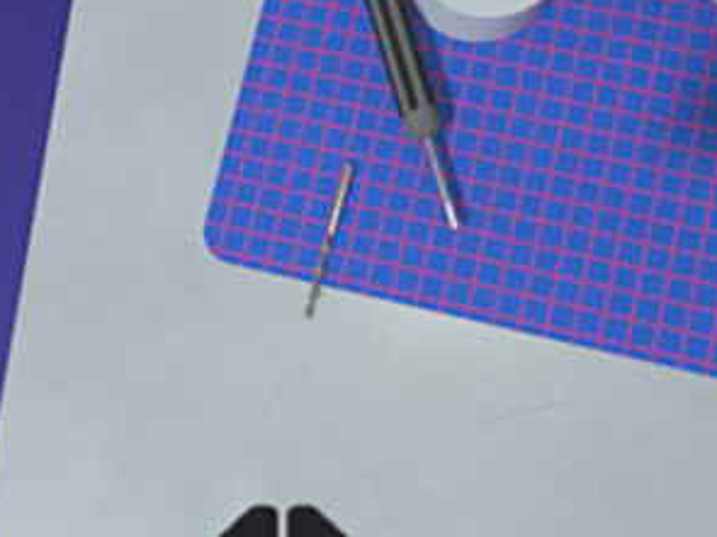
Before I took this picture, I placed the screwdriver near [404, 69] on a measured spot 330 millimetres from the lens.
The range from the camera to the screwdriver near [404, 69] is 330 millimetres.
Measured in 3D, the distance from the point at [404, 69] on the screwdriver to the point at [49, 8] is 1134 millimetres.
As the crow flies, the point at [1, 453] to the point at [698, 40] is 366 millimetres.
